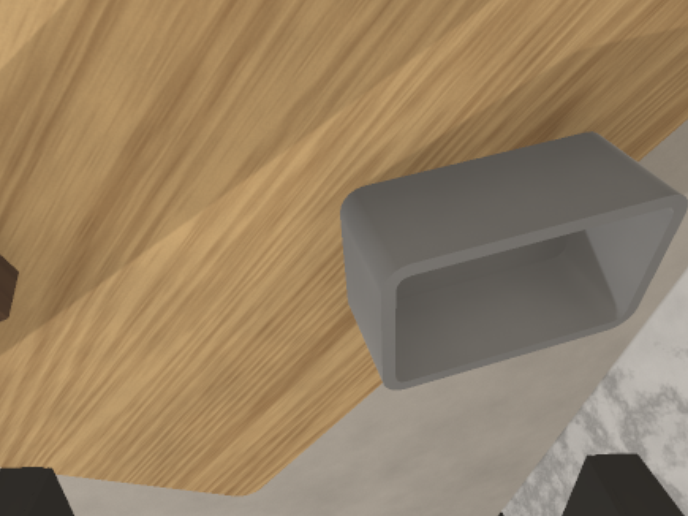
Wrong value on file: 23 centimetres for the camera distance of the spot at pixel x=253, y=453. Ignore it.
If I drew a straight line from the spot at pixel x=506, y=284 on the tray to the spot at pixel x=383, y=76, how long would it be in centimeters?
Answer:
The straight-line distance between the spot at pixel x=506, y=284 on the tray and the spot at pixel x=383, y=76 is 12 centimetres.
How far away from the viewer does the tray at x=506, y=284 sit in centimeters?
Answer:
The z-distance from the camera to the tray at x=506, y=284 is 24.7 centimetres.
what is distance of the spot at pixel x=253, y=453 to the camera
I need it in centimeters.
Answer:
The camera sees the spot at pixel x=253, y=453 at a depth of 29.8 centimetres.
